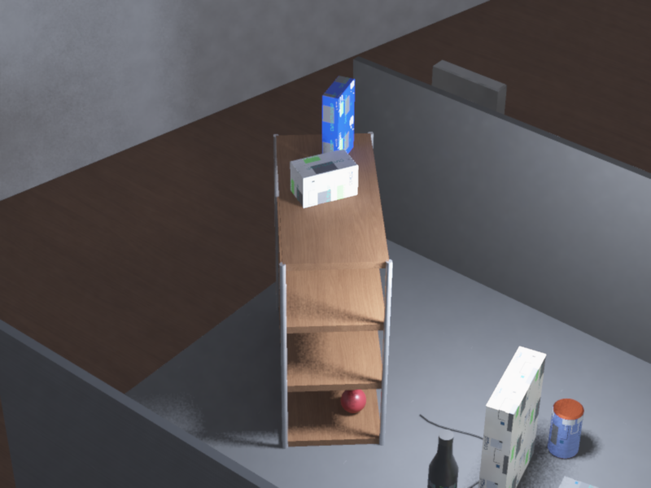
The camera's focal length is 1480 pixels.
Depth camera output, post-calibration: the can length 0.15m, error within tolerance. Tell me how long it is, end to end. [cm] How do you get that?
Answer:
Real size = 15.0 cm, as given
Answer: 15.0 cm
